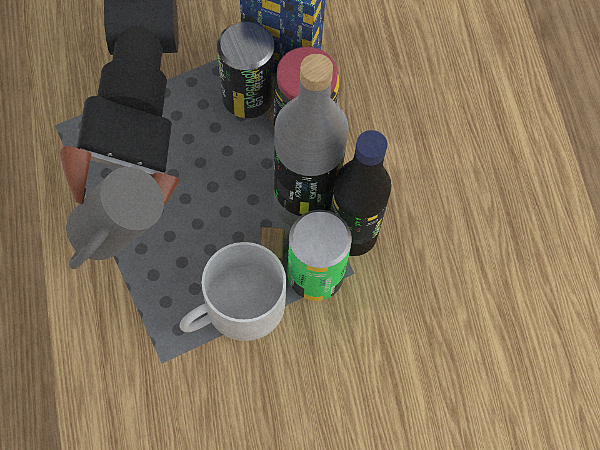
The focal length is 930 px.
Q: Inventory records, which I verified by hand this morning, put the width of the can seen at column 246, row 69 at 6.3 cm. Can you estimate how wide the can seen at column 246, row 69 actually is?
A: 6.3 cm
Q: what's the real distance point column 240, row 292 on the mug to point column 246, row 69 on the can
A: 25.6 cm
